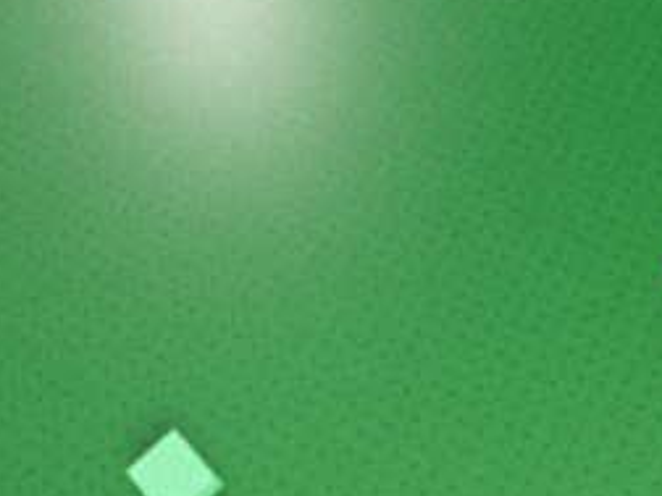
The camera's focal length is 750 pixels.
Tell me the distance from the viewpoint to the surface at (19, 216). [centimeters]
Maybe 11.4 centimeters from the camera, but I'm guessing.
48.1

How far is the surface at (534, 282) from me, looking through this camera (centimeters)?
44.3

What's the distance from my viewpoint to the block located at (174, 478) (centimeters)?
38.3

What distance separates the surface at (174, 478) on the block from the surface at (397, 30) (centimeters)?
33.5

